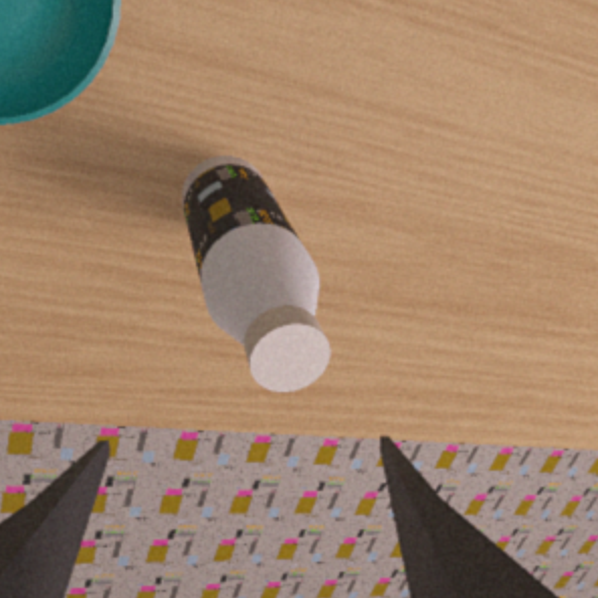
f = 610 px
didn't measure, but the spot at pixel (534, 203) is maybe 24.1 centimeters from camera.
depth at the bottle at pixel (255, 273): 23.8 centimeters.
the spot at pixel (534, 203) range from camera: 41.2 centimeters.
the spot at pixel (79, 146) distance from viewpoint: 31.6 centimeters.
